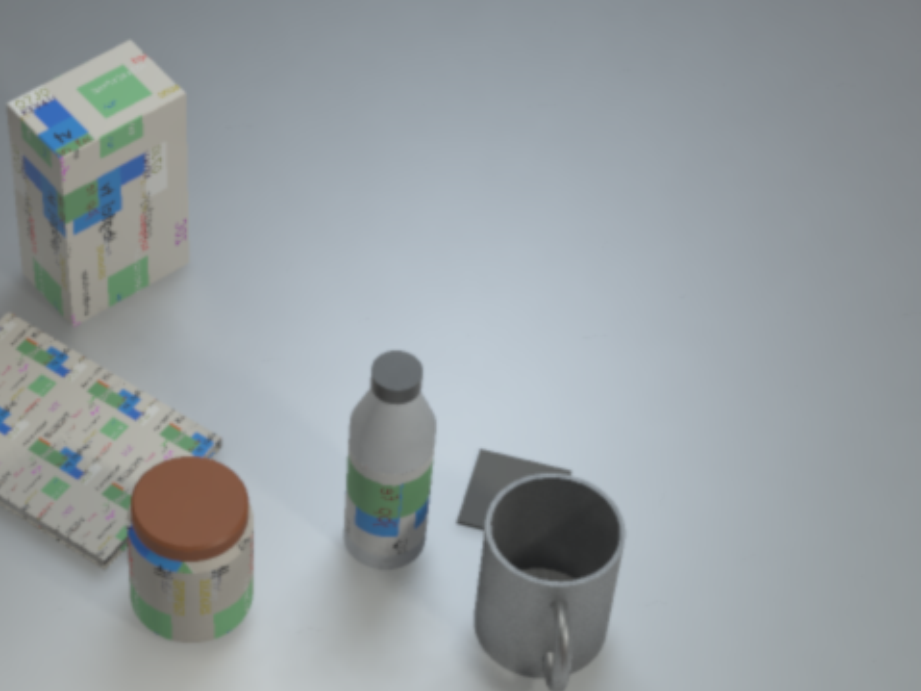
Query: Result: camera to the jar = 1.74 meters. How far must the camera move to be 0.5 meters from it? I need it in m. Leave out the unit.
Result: 1.24
